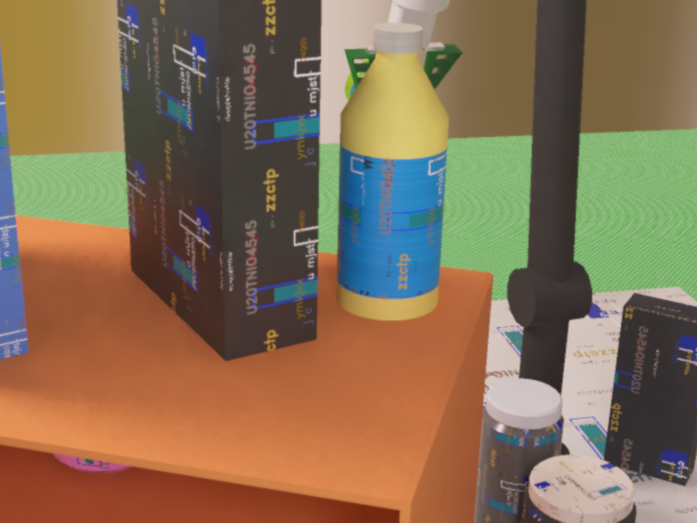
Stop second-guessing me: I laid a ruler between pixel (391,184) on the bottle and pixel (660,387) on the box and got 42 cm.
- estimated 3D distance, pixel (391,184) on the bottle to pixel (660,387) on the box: 42 cm.
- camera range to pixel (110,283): 69.9 cm.
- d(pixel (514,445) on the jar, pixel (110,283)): 32.5 cm.
